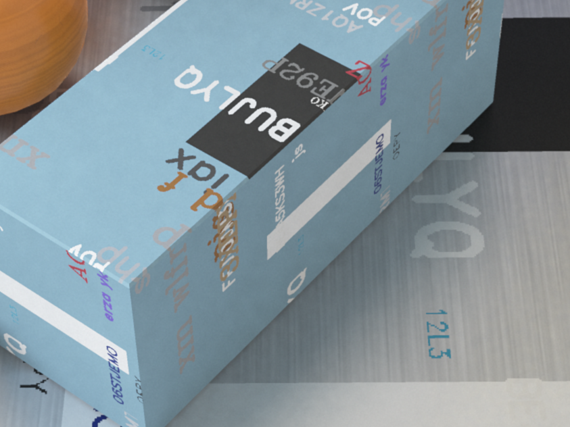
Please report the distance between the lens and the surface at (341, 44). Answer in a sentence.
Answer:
I'd estimate 532 millimetres.
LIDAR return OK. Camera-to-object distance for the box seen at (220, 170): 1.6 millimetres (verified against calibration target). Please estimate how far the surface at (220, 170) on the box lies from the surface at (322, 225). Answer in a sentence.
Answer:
It's about 64 millimetres.
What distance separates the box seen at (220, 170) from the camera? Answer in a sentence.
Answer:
Roughly 496 millimetres. The 1.6 millimetres figure must have the wrong number or unit.
